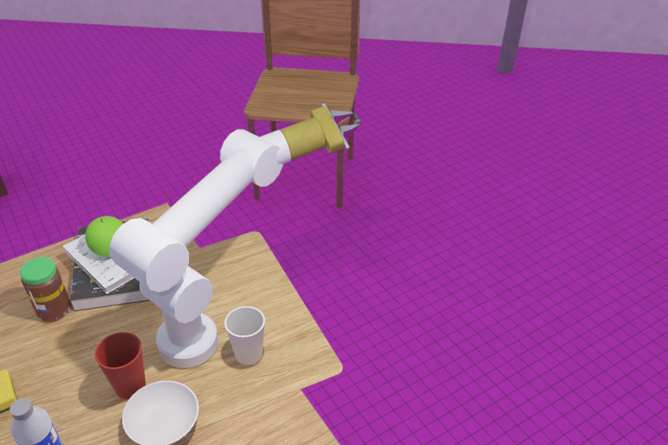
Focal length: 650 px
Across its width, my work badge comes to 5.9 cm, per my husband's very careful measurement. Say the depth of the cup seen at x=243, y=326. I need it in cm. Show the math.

True size ≈ 6.0 cm
Endpoints: (228, 335), (263, 335)
Size in the image = 263 − 228 = 35 px
Distance = focal length × true size ÷ size in the image = 650 × 6.0 ÷ 35 = 111.4 cm
